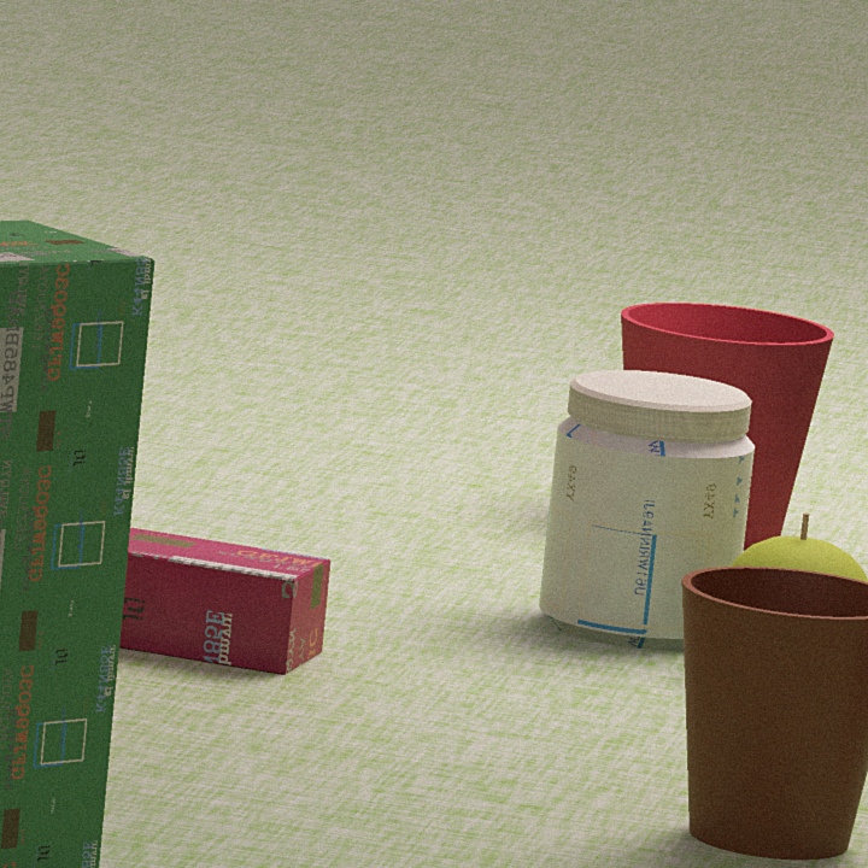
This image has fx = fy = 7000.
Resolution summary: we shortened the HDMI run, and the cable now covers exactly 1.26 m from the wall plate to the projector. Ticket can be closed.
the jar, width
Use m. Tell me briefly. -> The true width of the jar is 0.08 m.
